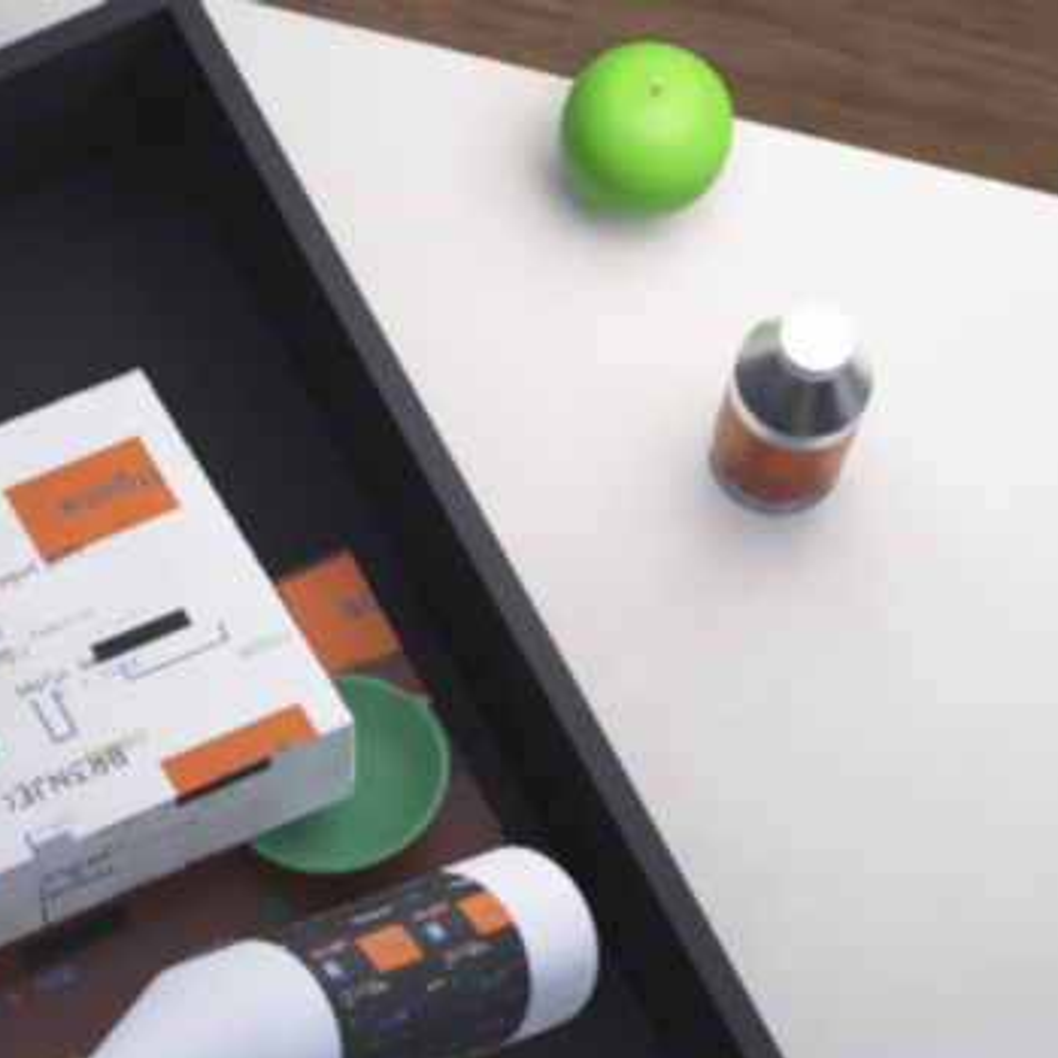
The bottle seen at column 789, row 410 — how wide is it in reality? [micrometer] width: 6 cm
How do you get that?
Actual span ≈ 6.0 cm, as given
Answer: 6.0 cm
